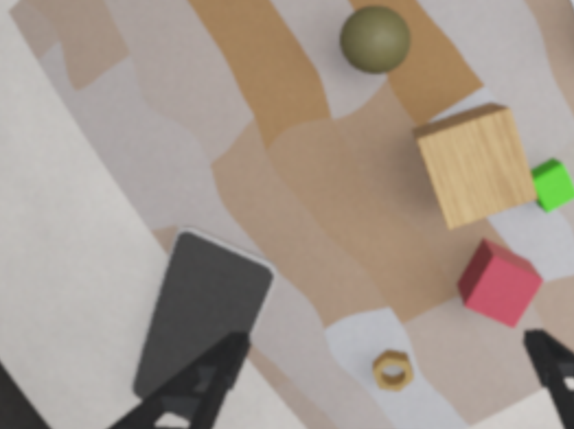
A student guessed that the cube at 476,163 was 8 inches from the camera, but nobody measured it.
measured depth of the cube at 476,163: 10 inches.
